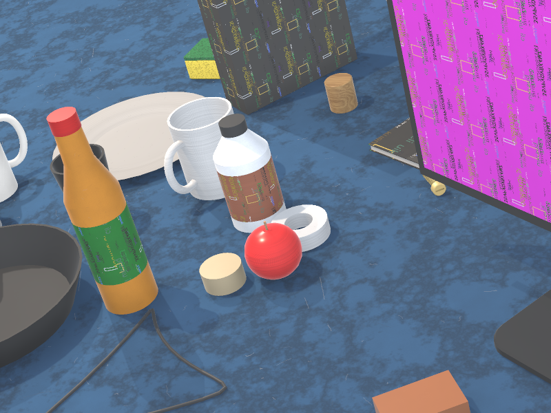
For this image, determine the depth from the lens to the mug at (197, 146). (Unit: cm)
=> 130.2 centimeters
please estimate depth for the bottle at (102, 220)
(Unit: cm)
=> 112.4 centimeters
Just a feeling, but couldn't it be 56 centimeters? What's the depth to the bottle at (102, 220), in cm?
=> 112.4 centimeters
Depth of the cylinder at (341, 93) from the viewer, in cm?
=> 143.1 centimeters
